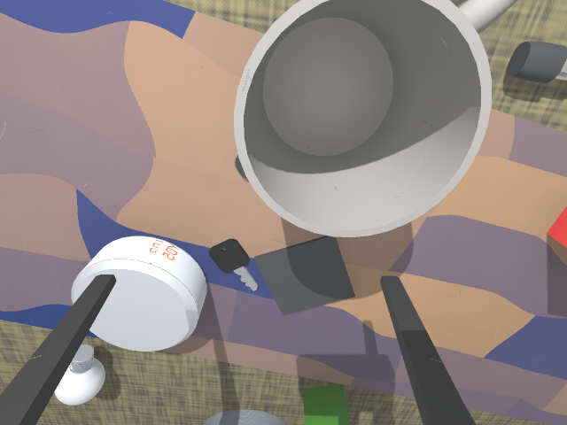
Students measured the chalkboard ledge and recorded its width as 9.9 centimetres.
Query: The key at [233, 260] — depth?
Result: Relative to the camera, the key at [233, 260] sits at a depth of 22.6 centimetres.
